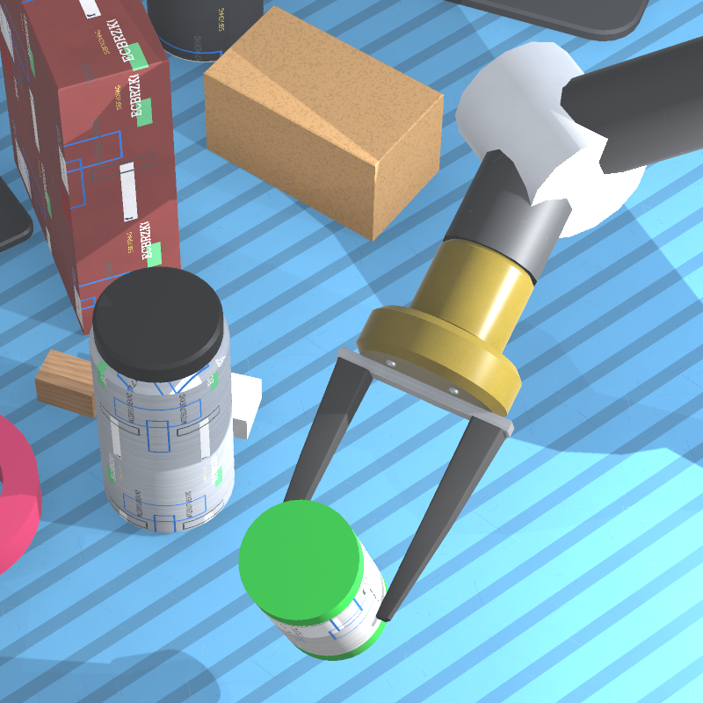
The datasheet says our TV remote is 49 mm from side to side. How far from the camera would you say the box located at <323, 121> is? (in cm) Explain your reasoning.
Actual size: about 14.7 cm
Edges: (216, 60), (429, 180)
Size in pixels = sqrt((429 - 216)^2 + (180 - 60)^2) = 244 px
Focal length: about 2600 px
Depth = focal length * actual size / size in pixels = 2600 * 14.7 / 244 = 156.6 cm
